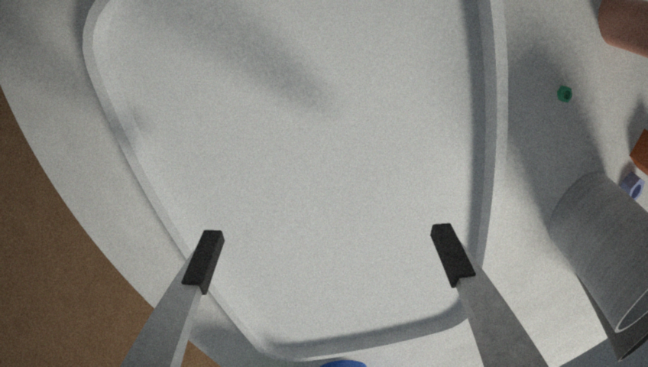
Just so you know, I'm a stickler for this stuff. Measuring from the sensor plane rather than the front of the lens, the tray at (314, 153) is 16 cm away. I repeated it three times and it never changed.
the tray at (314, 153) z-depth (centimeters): 16
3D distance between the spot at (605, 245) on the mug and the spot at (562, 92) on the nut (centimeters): 10.5
